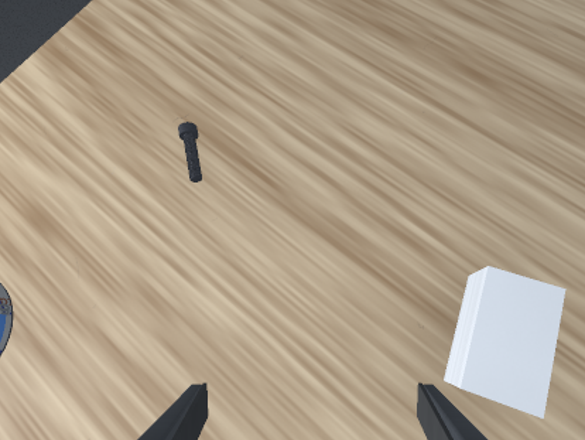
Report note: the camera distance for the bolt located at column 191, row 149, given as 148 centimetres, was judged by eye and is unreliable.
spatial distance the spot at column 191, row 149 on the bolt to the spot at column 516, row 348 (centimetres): 16
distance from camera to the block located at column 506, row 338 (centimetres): 12
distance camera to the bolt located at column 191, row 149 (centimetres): 18
